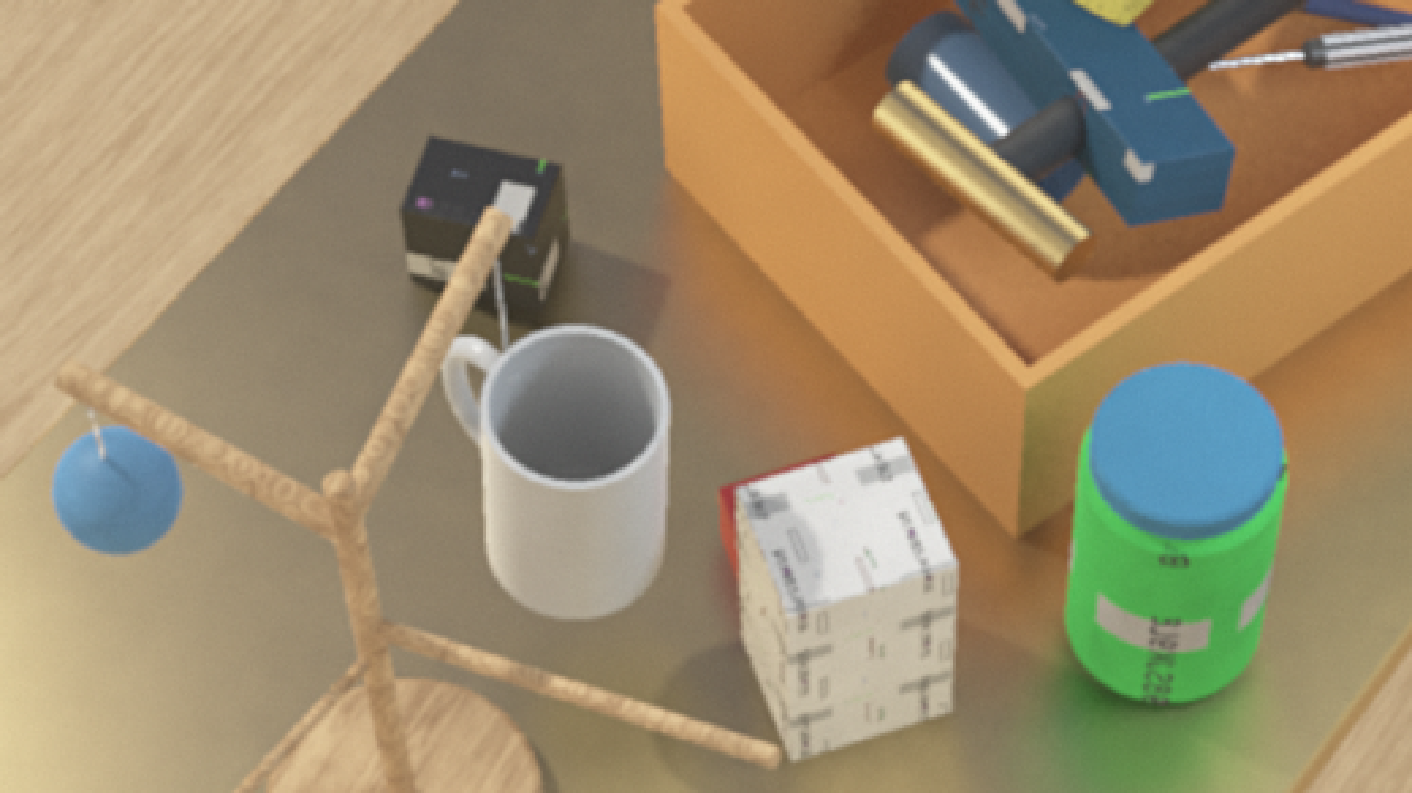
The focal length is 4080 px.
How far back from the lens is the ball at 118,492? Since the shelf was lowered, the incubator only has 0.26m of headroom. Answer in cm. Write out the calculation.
Physical span: about 5.0 cm
Edge pixels: (71, 446), (162, 536)
Span in pixels = sqrt((162 - 71)^2 + (536 - 446)^2) = 128 px
Distance from the camera = focal length * physical span / span in pixels = 4080 * 5.0 / 128 = 159.4 cm
